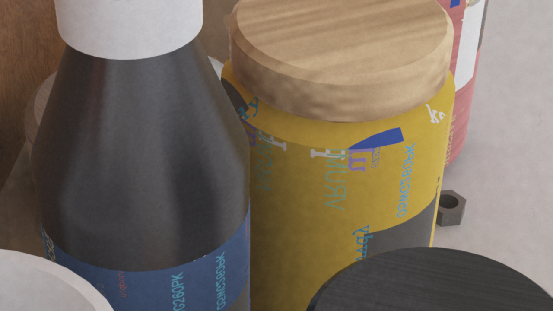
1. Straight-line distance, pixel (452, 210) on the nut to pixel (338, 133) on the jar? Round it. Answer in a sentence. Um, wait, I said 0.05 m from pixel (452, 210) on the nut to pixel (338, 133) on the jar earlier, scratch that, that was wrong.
The vector from pixel (452, 210) on the nut to pixel (338, 133) on the jar has a length of 0.12 m.
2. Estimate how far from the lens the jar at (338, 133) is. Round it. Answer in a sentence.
Seen from the camera, the jar at (338, 133) lies at a depth of 0.26 m.
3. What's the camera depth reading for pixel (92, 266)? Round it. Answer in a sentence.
Pixel (92, 266) has a depth from the camera of 0.22 m.
